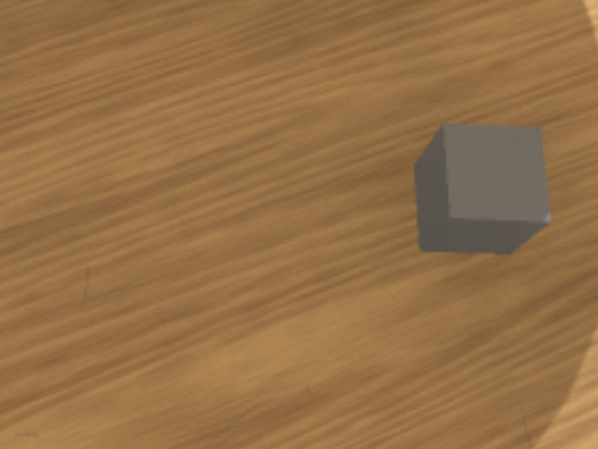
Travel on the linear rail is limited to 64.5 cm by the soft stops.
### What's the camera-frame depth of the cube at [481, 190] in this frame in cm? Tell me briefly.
Looks like 16.7 cm.

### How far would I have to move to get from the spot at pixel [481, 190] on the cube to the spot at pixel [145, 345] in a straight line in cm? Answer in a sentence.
I'd say 7.2 cm.

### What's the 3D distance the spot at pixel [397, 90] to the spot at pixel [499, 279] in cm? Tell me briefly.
Approximately 4.8 cm.

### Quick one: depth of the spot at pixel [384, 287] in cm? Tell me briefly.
17.9 cm, roughly.

